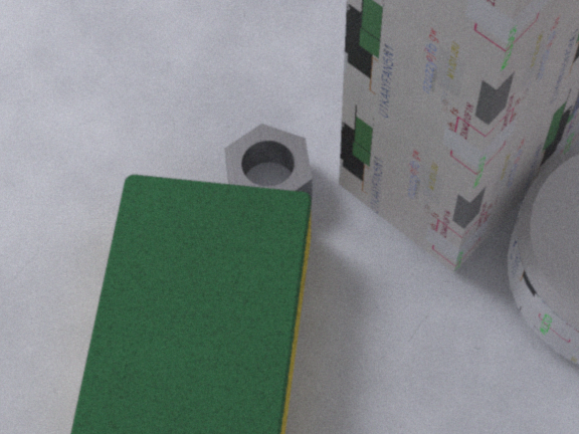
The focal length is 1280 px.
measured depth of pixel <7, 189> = 0.51 meters
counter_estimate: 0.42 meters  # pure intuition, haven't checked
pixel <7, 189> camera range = 0.51 meters
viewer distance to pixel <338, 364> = 0.48 meters
